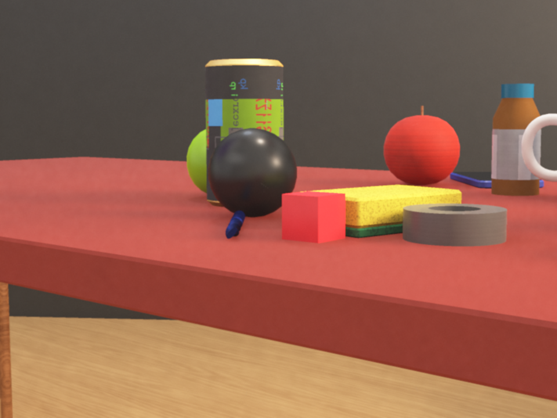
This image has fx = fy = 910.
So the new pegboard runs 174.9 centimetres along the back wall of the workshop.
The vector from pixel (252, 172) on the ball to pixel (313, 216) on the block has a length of 11.4 centimetres.
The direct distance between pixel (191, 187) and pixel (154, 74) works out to 265.4 centimetres.
